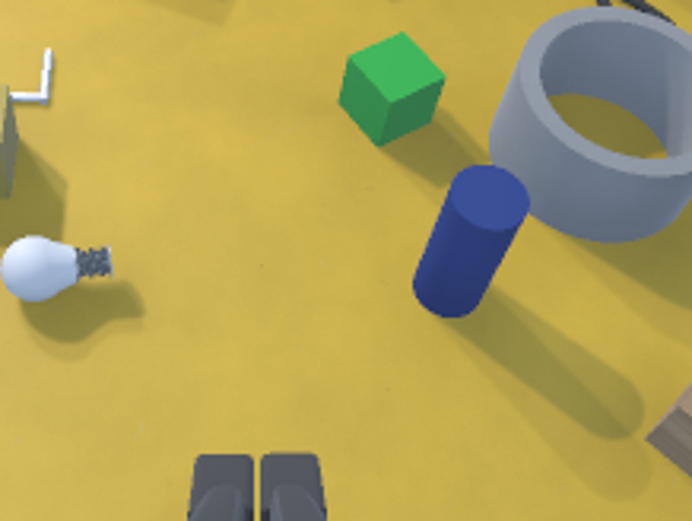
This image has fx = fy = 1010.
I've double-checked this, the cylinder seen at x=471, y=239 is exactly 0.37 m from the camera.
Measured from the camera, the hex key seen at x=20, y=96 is 0.44 m away.
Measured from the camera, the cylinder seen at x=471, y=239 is 0.37 m away.
